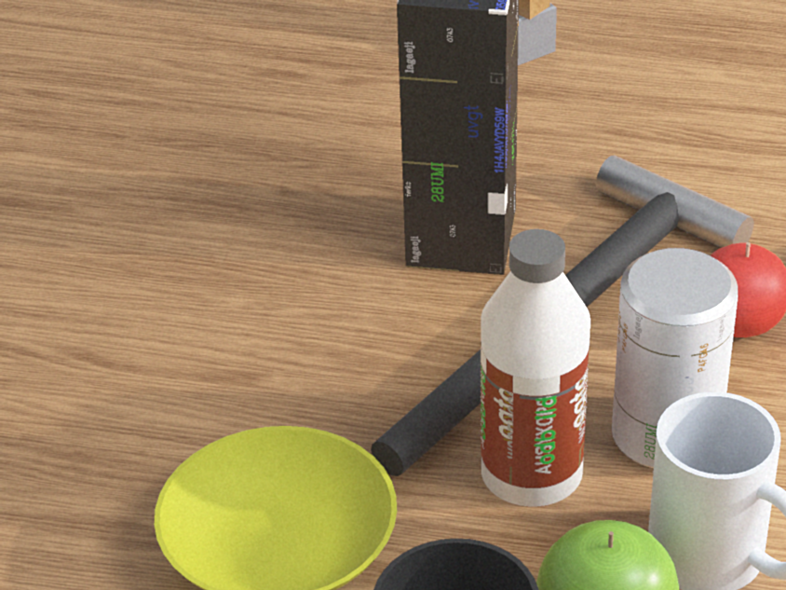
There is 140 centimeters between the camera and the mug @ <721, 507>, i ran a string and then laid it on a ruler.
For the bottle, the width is 7.5 centimeters.
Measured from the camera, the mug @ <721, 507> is 140 centimeters away.
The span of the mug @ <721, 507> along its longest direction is 14.4 centimeters.
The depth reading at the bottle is 143 centimeters.
